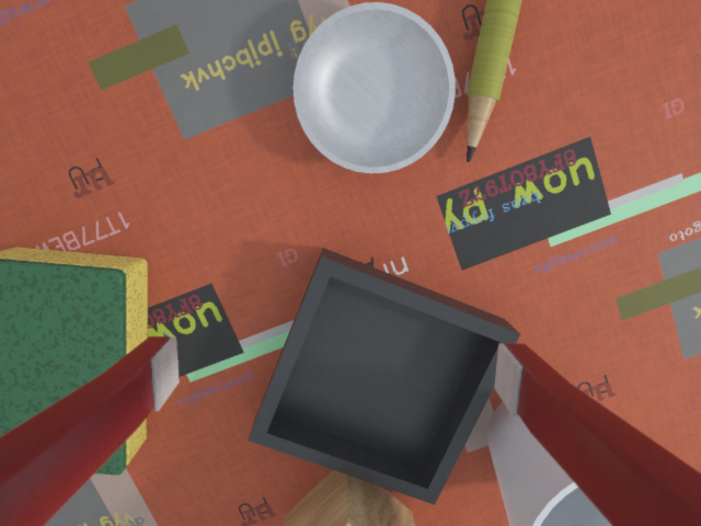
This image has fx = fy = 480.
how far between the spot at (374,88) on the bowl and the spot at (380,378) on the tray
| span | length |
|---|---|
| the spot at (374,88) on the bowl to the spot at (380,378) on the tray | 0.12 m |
0.12 m

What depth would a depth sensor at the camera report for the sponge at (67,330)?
about 0.177 m

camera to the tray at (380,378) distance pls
about 0.209 m

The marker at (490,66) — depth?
about 0.173 m

